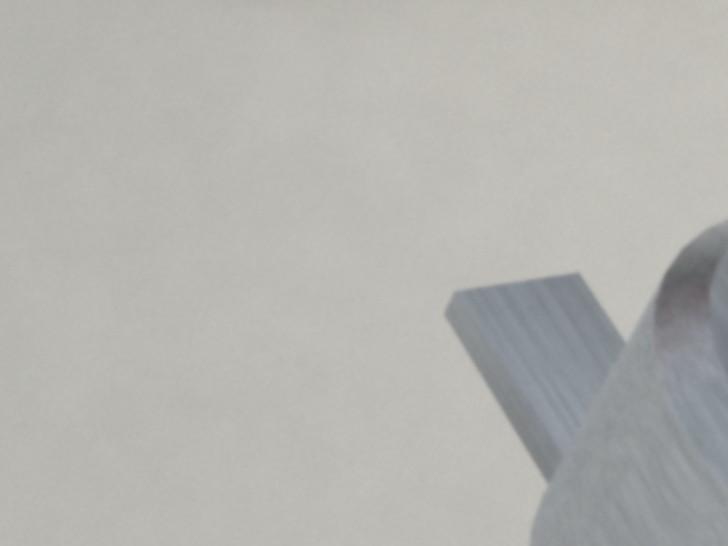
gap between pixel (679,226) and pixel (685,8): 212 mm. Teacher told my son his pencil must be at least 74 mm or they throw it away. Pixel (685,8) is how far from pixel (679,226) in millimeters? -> 212
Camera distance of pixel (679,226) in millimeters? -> 1749
